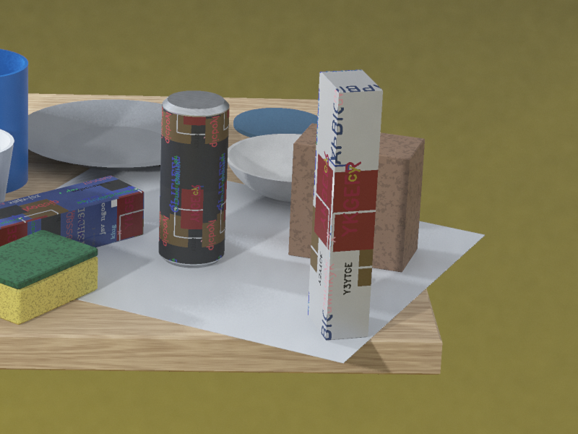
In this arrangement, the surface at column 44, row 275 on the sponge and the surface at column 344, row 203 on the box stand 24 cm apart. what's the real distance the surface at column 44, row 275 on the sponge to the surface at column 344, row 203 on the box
24 cm
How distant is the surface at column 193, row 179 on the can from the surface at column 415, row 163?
Approximately 18 cm
